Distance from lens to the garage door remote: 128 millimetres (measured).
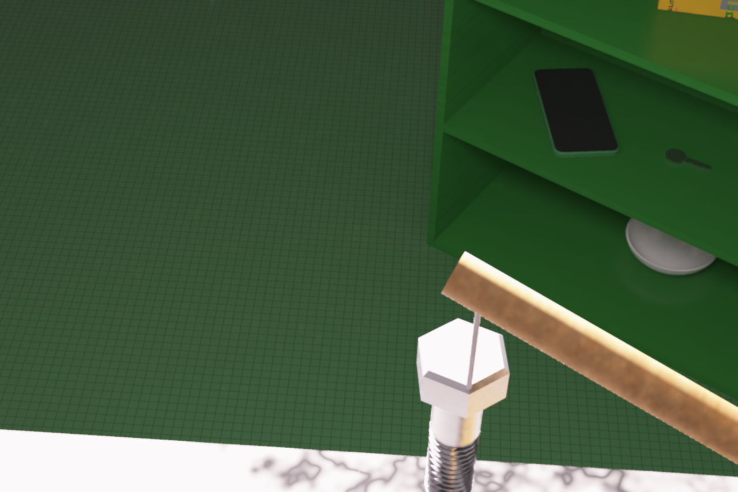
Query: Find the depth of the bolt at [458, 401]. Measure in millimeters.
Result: ~356 millimetres
